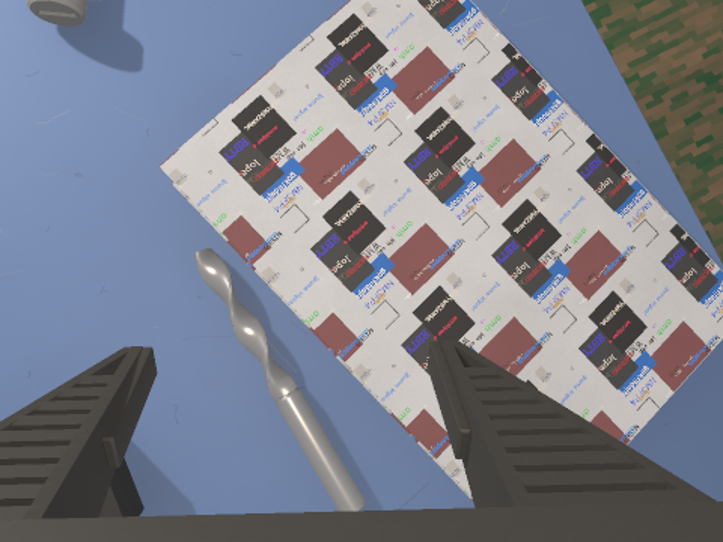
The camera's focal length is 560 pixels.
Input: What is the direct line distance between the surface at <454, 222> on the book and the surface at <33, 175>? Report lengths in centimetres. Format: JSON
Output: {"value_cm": 18}
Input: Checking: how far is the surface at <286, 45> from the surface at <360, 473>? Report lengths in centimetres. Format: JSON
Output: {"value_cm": 19.6}
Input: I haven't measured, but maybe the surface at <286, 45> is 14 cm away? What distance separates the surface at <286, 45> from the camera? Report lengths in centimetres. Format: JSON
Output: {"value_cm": 25.6}
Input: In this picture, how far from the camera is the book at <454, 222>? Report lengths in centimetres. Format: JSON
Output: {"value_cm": 23.2}
